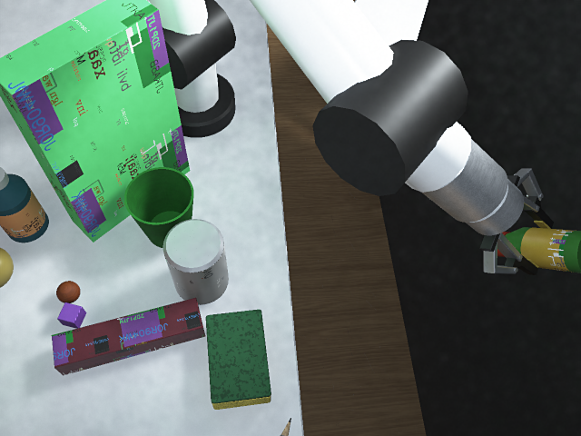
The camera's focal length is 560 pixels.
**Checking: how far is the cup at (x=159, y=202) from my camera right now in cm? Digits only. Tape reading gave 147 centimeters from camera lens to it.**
147

